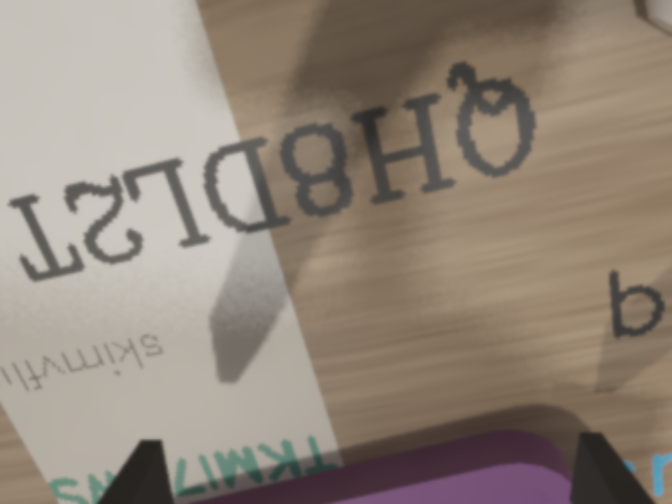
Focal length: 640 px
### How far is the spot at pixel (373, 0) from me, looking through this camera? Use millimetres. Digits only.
117

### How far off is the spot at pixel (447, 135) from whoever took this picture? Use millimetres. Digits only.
124

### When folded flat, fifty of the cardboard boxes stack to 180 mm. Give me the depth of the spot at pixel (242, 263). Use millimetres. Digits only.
136

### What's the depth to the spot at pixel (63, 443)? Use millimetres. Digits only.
157

